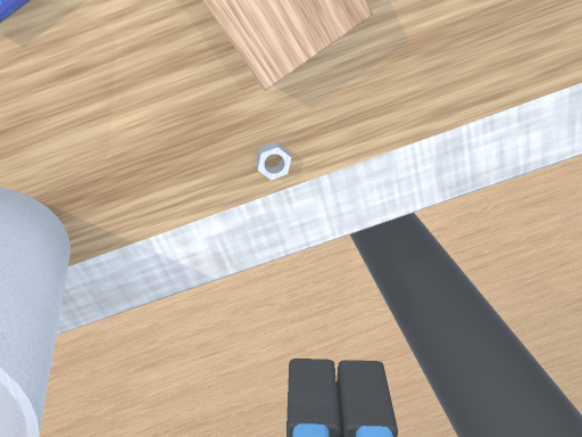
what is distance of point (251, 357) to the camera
1.173 m.

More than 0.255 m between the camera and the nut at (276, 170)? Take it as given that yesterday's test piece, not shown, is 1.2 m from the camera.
No

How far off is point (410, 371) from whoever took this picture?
I'd say 1.296 m.

